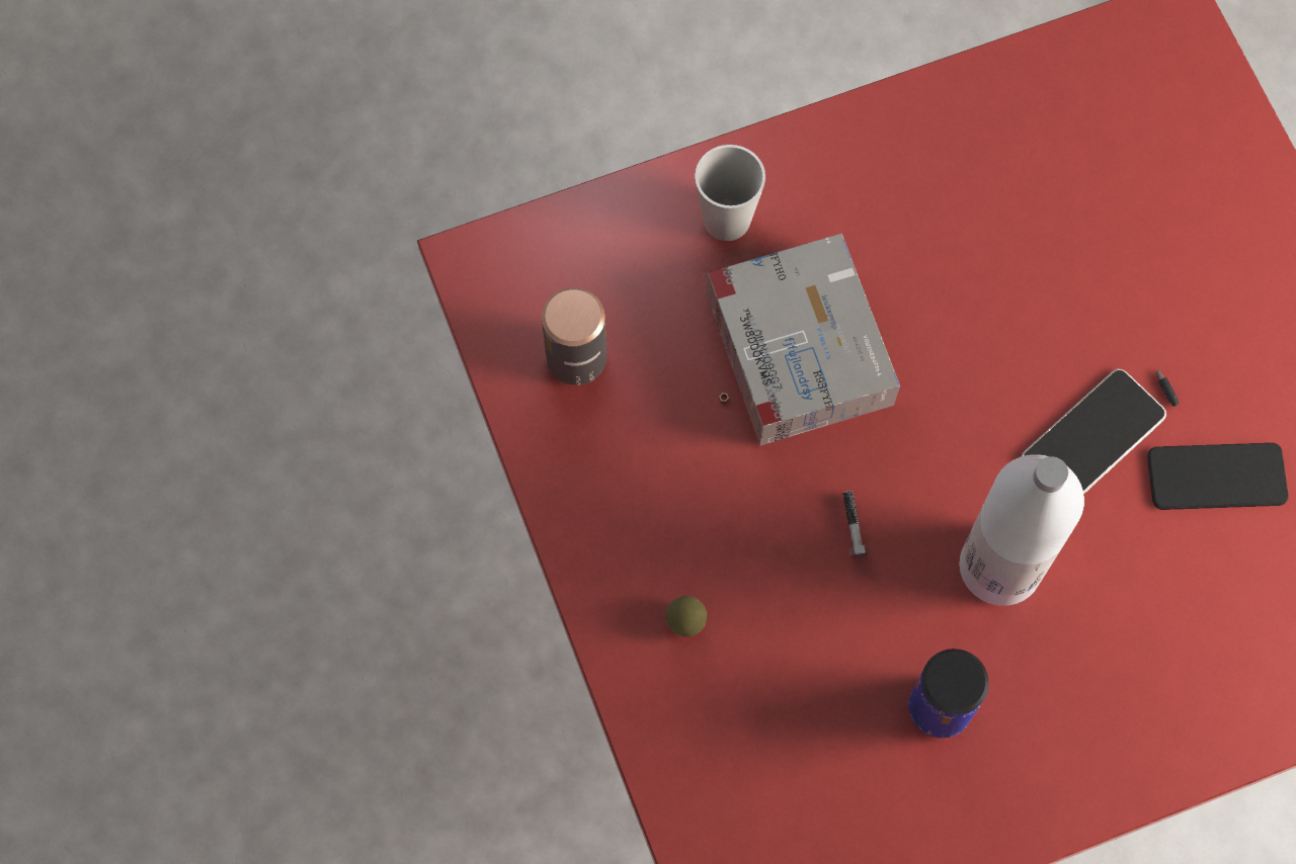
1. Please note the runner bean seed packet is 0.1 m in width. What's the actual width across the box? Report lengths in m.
Somewhere near 0.16 m.
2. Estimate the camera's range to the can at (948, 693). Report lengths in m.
Maybe 2.15 m.
